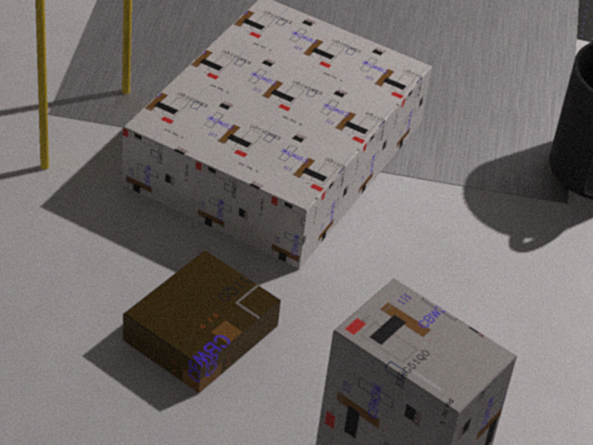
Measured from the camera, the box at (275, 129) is 124.4 cm away.
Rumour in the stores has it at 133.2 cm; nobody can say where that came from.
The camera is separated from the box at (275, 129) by 124.4 cm.
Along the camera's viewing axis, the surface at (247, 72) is 129.1 cm out.
